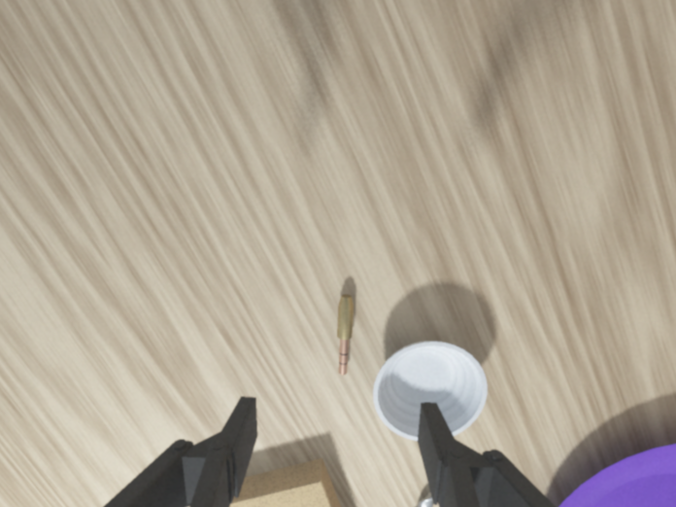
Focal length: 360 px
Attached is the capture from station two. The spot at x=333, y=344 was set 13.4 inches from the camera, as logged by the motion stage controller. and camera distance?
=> Along the camera's viewing axis, the spot at x=333, y=344 is 13.4 inches out.
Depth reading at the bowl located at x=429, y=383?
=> Along the camera's viewing axis, the bowl located at x=429, y=383 is 13.5 inches out.
